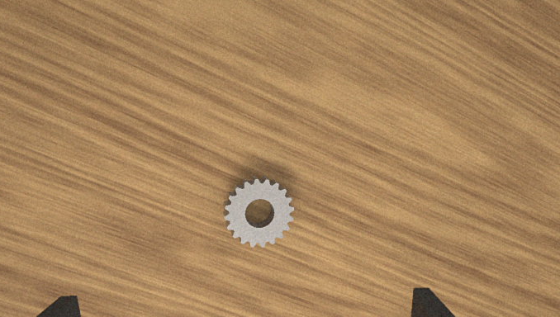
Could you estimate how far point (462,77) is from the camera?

19.6cm

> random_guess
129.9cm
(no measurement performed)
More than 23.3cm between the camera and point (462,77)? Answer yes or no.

no

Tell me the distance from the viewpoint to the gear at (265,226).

17.9cm

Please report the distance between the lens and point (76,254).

17.5cm

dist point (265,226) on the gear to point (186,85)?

6cm

